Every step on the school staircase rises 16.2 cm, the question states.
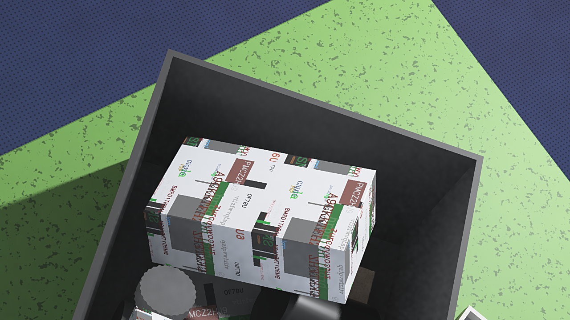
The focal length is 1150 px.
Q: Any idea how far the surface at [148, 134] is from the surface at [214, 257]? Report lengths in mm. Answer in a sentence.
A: From the surface at [148, 134] to the surface at [214, 257] it is 151 mm.
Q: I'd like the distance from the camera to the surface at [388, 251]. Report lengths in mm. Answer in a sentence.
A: Seen from the camera, the surface at [388, 251] lies at a depth of 1219 mm.
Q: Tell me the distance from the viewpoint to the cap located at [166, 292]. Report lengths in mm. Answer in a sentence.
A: Measured from the camera, the cap located at [166, 292] is 992 mm away.
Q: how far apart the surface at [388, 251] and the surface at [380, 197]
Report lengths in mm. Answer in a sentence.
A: Taking depth into account, the surface at [388, 251] and the surface at [380, 197] are 100 mm apart.
